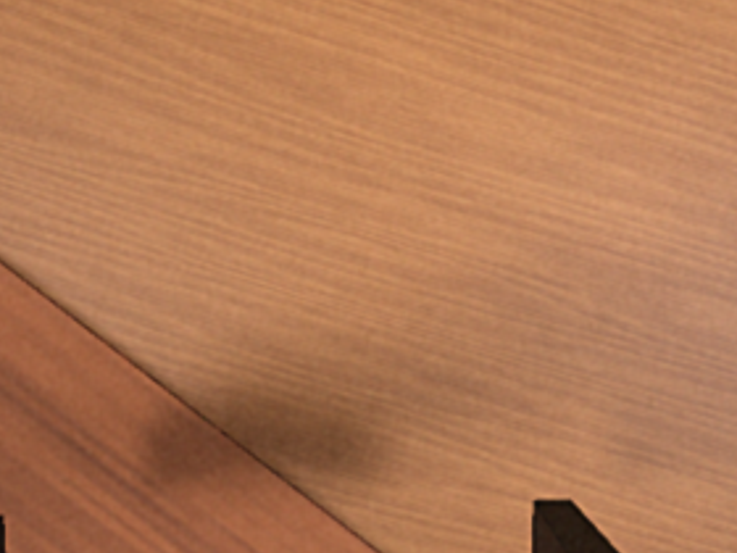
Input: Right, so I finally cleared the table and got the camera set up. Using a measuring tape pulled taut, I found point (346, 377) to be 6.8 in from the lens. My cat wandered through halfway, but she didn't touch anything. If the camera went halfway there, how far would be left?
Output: 3.4 in.
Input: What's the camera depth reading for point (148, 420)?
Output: About 6.7 in.
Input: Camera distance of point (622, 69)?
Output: About 6.6 in.
